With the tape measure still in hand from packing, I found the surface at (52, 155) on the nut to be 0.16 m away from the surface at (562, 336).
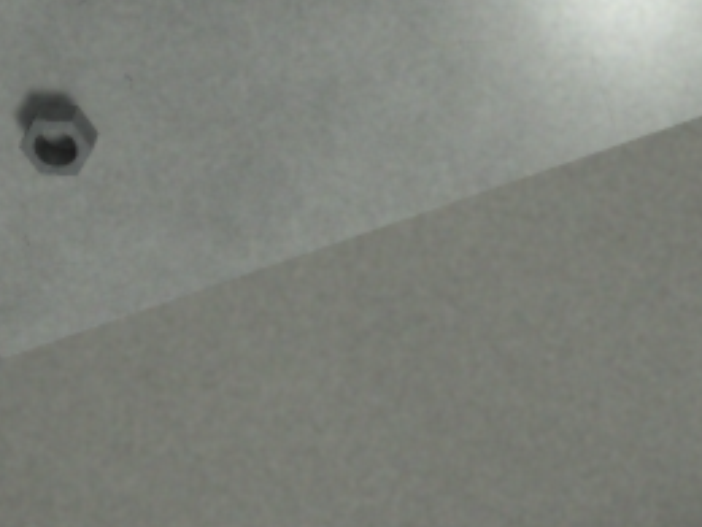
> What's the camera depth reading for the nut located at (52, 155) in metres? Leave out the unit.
0.301
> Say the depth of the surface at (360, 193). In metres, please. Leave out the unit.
0.314
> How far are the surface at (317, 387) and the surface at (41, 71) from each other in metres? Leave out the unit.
0.133
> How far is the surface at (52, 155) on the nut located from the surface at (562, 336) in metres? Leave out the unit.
0.16
